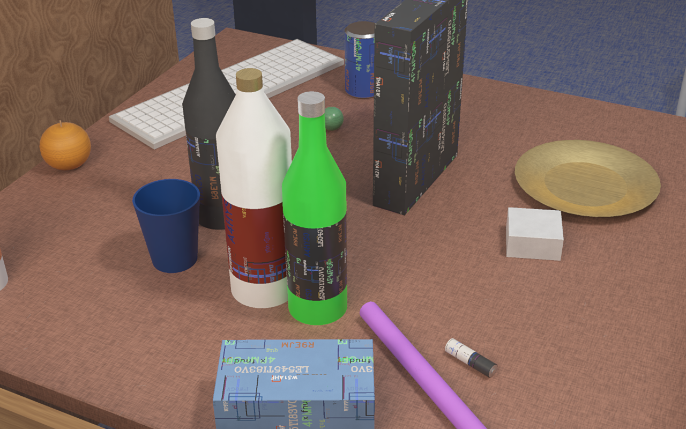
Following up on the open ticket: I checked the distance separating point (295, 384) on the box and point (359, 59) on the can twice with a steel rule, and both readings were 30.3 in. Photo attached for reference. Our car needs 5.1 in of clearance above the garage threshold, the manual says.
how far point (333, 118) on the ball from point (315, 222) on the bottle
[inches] about 19.5 in
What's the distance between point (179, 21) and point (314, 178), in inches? about 118.5 in
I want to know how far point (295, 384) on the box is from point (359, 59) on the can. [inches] 30.3 in
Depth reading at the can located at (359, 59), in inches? about 64.9 in
